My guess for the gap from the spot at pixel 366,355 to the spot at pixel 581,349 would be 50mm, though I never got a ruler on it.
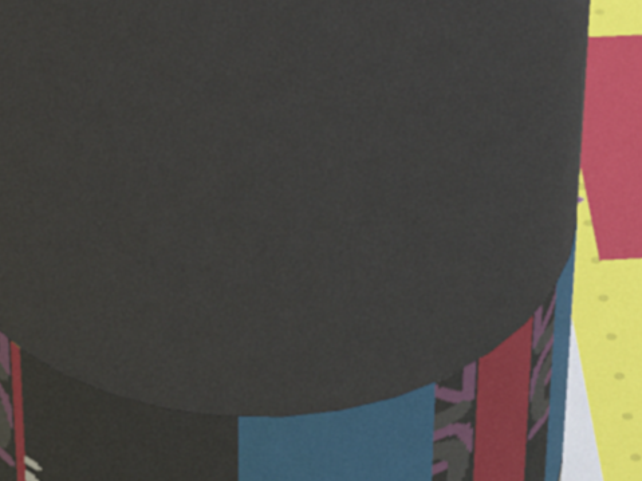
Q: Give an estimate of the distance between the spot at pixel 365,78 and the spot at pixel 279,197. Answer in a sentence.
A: That's roughly 16mm.
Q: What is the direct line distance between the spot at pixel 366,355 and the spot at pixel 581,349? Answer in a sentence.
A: My estimate is 237mm.
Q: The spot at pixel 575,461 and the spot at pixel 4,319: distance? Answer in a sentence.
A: It's about 218mm.
